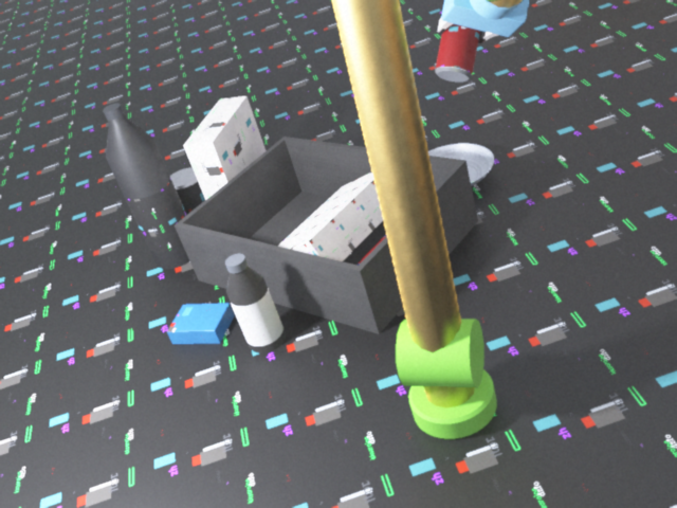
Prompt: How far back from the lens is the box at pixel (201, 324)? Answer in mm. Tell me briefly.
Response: Roughly 1343 millimetres from the viewpoint.

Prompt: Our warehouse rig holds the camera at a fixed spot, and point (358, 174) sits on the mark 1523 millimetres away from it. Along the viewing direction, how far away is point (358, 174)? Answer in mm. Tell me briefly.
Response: It's 1523 millimetres, as stated.

